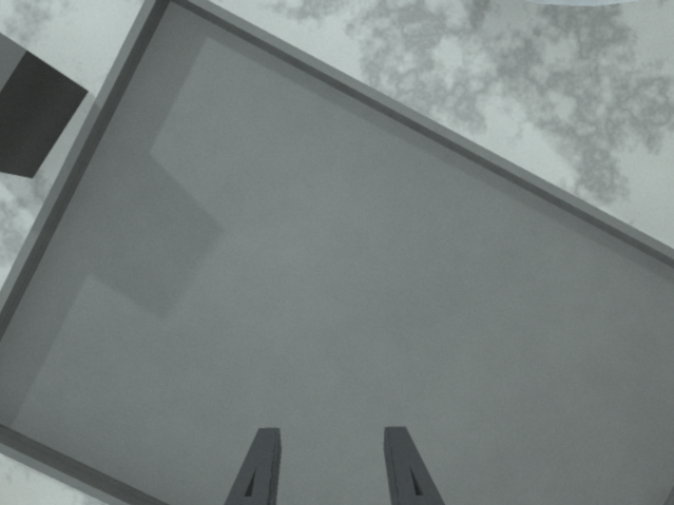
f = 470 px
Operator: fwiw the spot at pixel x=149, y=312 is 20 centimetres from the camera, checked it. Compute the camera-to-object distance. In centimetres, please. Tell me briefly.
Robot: The camera is 20 centimetres from the spot at pixel x=149, y=312.
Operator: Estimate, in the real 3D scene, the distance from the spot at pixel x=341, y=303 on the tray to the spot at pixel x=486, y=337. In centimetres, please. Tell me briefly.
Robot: It comes to 7 centimetres.
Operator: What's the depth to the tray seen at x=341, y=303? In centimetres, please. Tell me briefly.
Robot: That's 21 centimetres.
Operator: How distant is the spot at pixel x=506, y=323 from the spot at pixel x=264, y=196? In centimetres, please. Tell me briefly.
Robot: 12 centimetres
